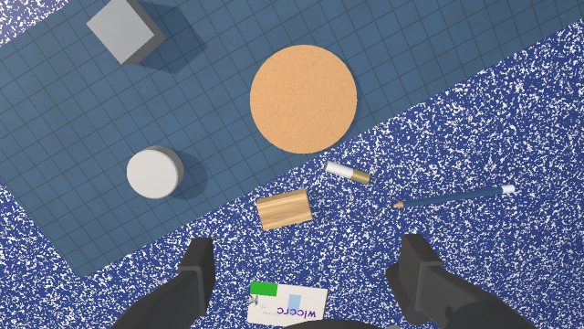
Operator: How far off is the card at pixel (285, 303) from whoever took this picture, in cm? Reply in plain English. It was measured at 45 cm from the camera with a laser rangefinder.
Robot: The camera sees the card at pixel (285, 303) at a depth of 45 cm.
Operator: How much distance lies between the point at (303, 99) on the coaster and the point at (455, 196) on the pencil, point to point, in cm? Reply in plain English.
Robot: Straight-line distance, the point at (303, 99) on the coaster to the point at (455, 196) on the pencil: 21 cm.
